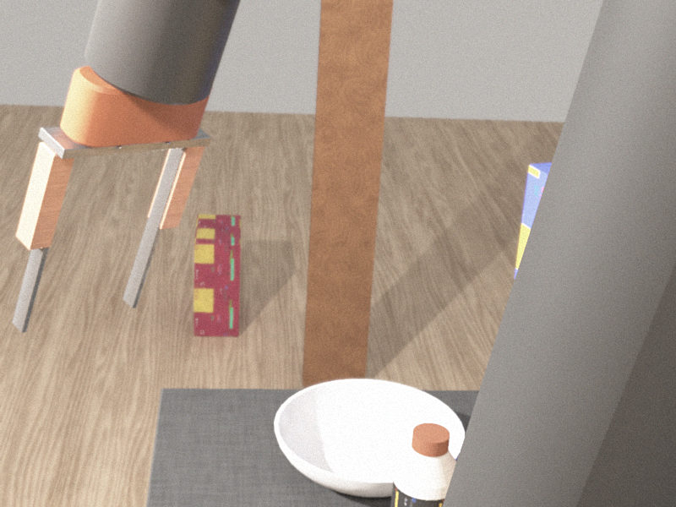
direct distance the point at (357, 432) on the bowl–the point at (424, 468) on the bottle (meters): 0.202
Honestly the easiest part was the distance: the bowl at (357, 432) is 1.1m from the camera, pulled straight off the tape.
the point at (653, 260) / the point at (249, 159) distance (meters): 4.678
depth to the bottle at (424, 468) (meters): 0.895
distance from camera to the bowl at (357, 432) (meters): 1.1
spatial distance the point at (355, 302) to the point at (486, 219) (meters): 1.517
